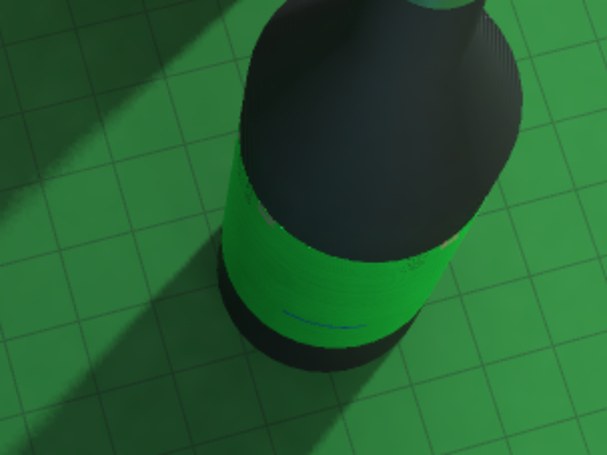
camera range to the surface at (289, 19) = 542 mm
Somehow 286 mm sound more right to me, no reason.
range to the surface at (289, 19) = 542 mm
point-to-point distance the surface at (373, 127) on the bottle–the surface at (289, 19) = 45 mm
